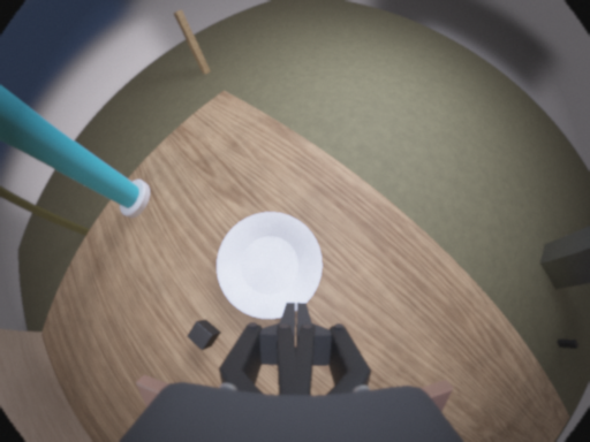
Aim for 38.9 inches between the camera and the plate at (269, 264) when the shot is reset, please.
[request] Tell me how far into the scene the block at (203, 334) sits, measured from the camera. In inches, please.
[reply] About 10.9 inches
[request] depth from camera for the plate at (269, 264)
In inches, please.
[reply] About 13 inches
